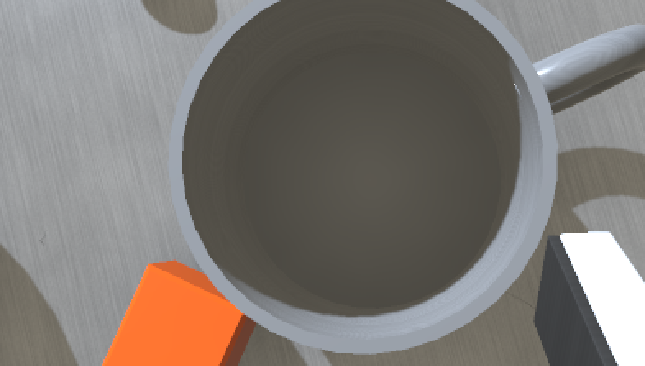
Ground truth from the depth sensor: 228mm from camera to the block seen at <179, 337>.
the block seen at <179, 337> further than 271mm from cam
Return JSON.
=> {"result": false}
